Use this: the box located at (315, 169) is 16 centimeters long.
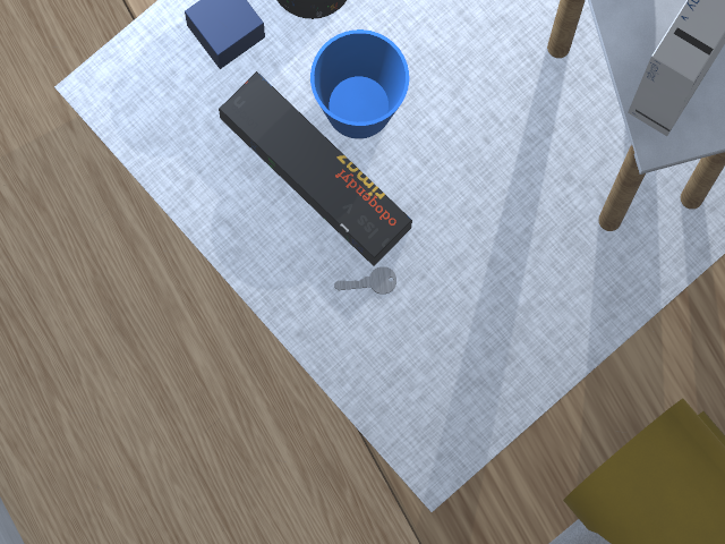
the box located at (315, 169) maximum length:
16 centimeters
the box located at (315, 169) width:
4 centimeters
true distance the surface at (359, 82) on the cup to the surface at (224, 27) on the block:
11 centimeters
